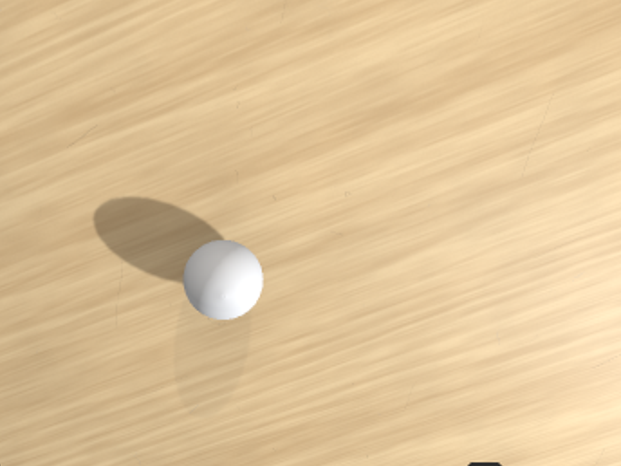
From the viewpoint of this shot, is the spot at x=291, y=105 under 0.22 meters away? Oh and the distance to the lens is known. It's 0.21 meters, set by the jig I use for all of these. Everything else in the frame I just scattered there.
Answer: yes
